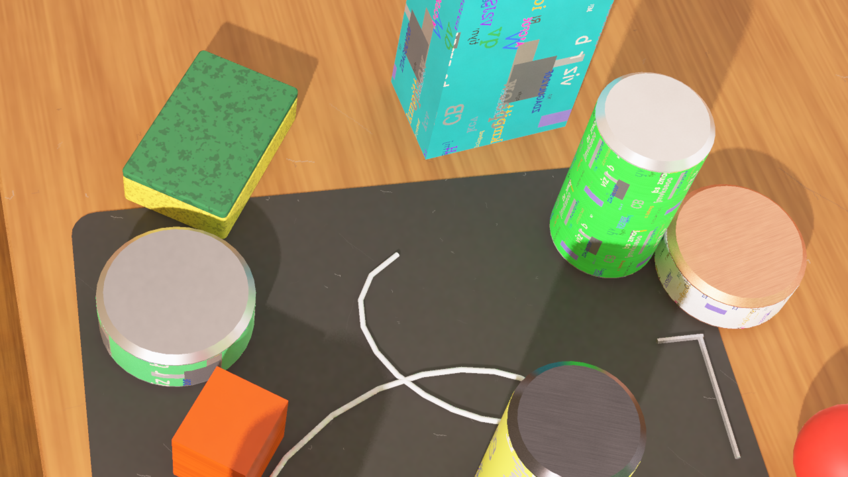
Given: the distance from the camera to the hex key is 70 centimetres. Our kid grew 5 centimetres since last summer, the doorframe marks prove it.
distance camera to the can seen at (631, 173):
64.2 centimetres.
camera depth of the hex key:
70 centimetres.
